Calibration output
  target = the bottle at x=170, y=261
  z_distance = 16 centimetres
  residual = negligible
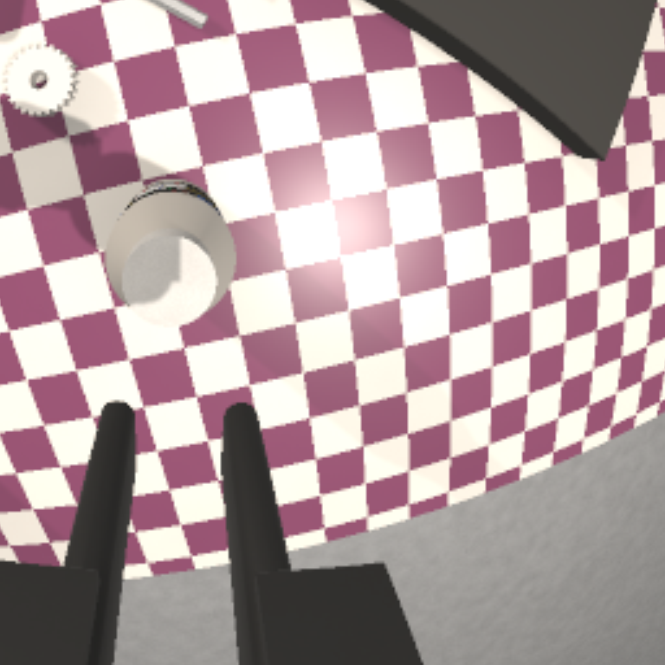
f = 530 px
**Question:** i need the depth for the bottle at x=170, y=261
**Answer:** The depth is 16 centimetres.

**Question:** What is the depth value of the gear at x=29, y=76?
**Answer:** It's 19.5 centimetres away.

